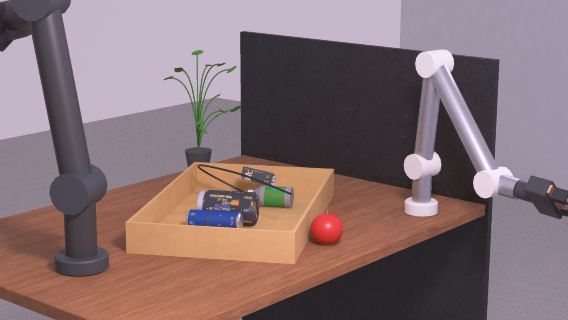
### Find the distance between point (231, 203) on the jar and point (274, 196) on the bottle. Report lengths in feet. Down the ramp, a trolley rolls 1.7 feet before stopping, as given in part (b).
About 0.7 feet apart.

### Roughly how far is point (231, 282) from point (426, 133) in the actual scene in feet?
~2.4 feet

